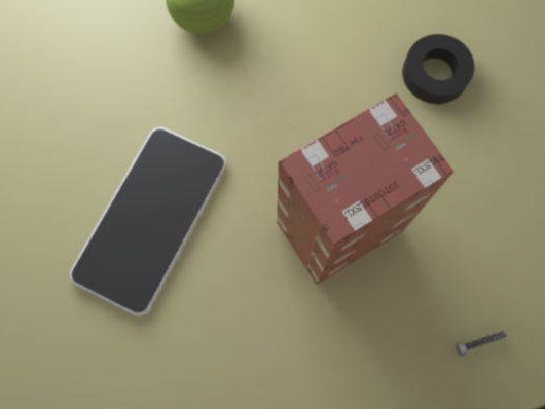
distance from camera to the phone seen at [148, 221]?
About 21.9 inches
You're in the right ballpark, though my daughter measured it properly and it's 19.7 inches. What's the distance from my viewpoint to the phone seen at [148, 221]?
19.7 inches
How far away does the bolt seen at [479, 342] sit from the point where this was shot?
About 18.7 inches
